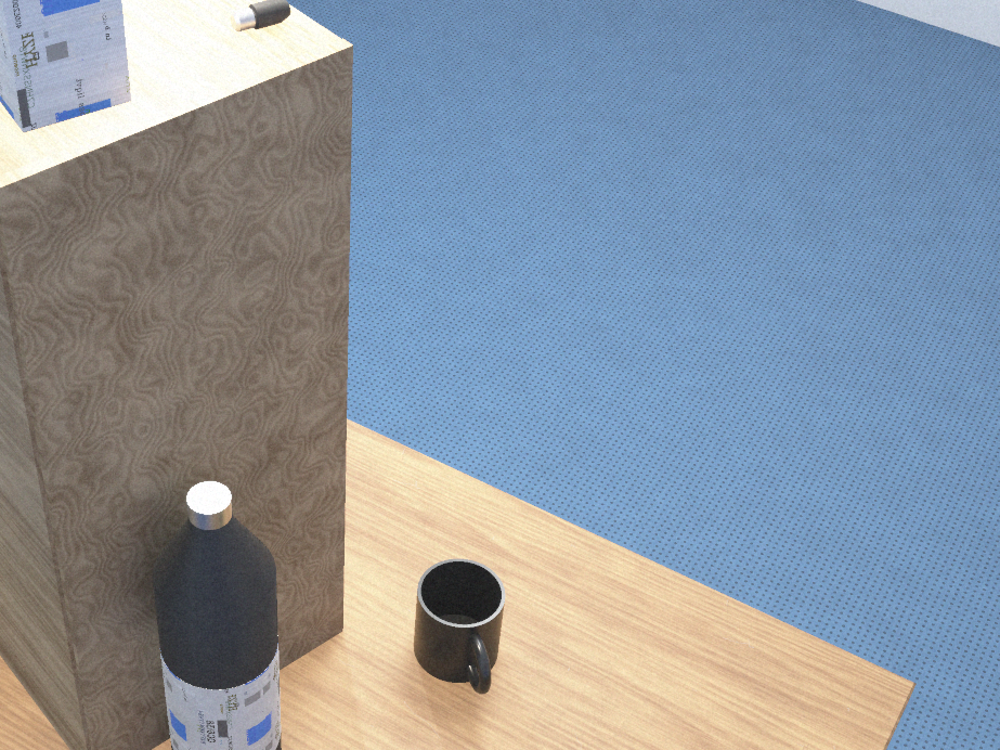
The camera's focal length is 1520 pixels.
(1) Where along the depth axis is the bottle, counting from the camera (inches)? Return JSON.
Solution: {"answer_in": 41.3}
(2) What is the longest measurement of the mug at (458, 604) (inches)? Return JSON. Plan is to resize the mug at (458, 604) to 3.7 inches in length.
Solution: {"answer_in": 4.1}
